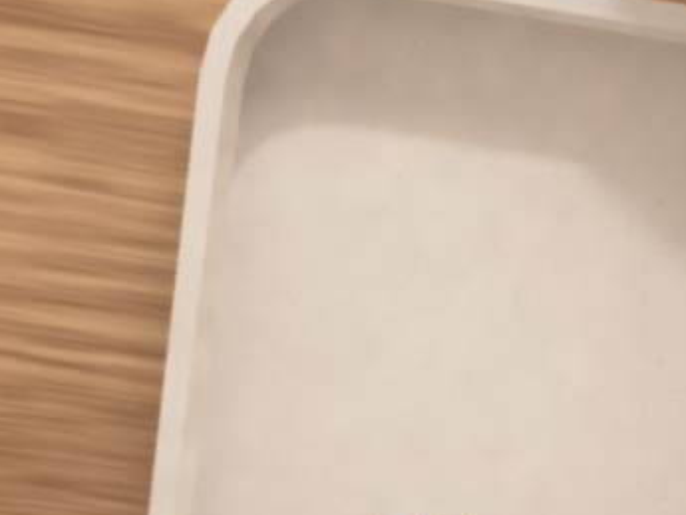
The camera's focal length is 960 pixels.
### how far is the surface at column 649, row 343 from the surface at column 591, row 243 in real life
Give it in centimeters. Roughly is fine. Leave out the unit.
2

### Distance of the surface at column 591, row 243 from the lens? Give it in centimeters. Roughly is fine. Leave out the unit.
17

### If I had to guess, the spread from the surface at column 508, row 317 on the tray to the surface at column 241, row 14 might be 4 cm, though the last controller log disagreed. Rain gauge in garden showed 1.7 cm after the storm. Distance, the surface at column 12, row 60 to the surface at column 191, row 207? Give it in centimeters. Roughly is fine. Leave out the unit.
5

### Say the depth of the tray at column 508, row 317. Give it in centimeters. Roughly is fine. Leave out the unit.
17

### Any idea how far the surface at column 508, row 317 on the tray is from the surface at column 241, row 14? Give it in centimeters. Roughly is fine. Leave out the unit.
7

